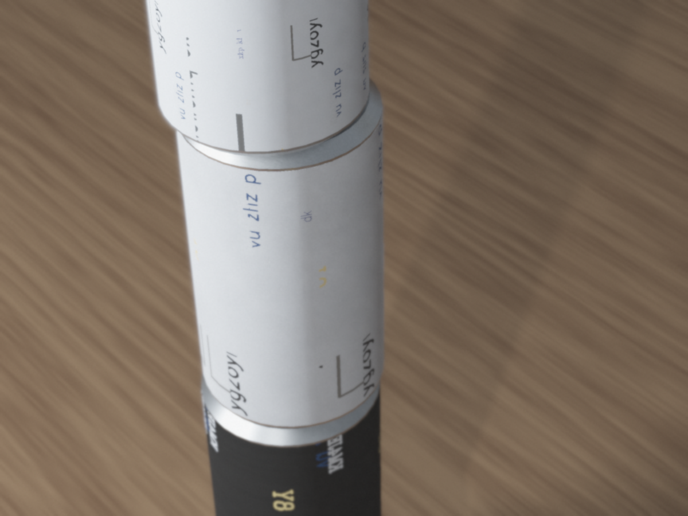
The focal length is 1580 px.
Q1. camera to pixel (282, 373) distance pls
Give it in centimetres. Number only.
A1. 53.5

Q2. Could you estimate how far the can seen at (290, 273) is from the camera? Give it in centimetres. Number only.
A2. 50.6

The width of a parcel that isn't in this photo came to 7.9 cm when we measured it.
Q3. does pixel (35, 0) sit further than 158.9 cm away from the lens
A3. no

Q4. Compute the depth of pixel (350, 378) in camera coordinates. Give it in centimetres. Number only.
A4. 54.7

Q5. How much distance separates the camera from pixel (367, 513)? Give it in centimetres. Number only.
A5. 60.4

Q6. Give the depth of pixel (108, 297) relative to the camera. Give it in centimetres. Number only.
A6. 90

